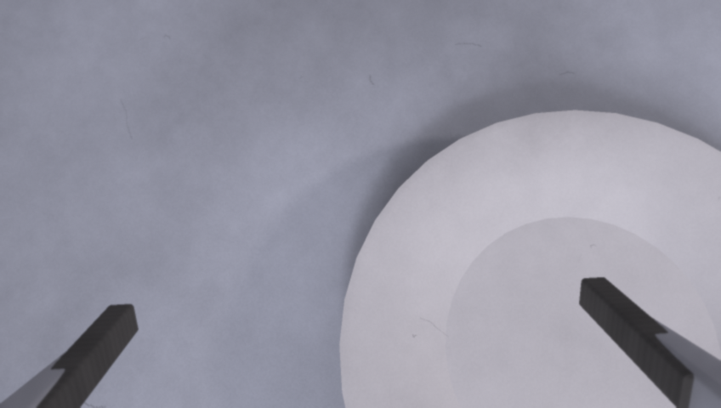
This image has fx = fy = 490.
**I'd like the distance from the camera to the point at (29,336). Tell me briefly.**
Depth: 19 cm.

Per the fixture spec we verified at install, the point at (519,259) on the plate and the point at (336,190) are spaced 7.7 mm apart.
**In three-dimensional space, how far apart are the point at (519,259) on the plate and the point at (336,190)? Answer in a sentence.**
Roughly 7.7 cm. The 7.7 mm figure must have the wrong number or unit.

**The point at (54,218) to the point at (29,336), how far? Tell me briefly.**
Somewhere around 4.7 cm.

